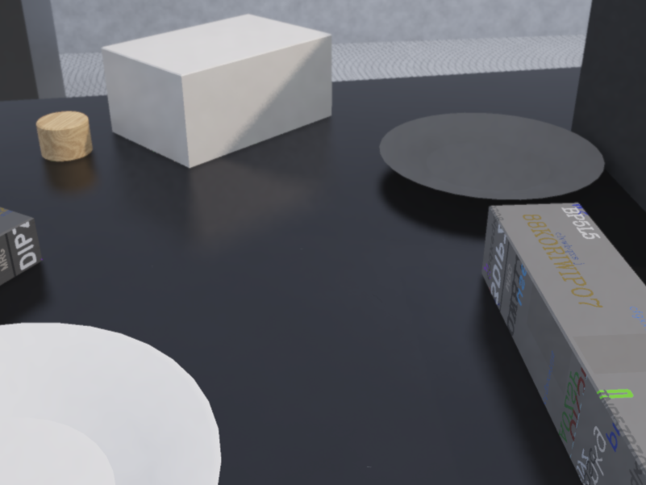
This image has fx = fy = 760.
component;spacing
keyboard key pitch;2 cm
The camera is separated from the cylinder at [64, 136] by 52 cm.
